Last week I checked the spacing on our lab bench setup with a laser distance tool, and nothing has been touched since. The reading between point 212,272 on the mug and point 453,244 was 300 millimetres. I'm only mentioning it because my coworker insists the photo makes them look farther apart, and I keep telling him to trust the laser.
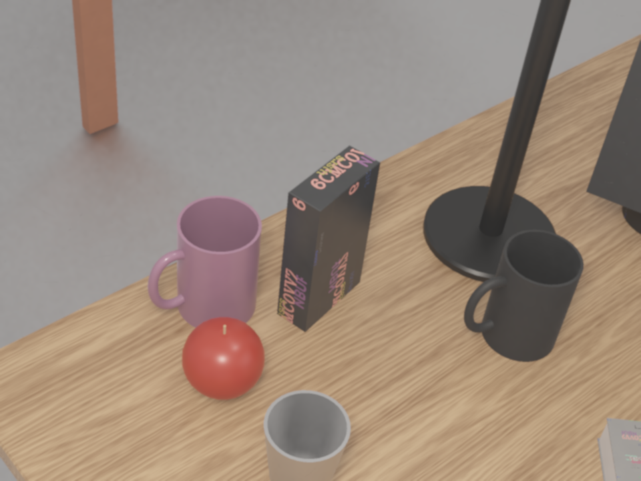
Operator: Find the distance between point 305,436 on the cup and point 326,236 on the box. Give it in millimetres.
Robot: 188 millimetres
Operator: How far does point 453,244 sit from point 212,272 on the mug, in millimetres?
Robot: 300 millimetres
